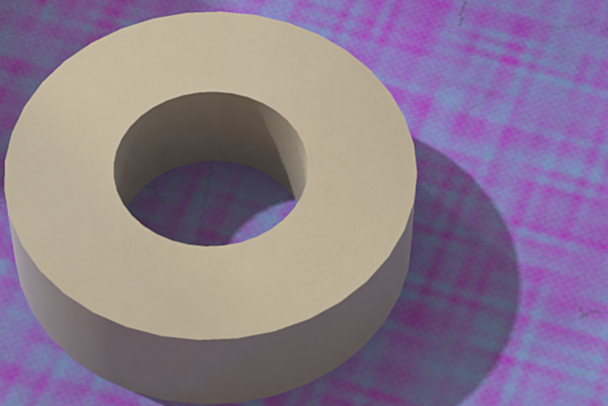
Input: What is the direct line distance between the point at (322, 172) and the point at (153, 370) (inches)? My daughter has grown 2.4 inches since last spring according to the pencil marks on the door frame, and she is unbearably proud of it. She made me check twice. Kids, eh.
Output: 1.7 inches.
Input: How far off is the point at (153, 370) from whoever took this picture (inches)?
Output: 14.6 inches.
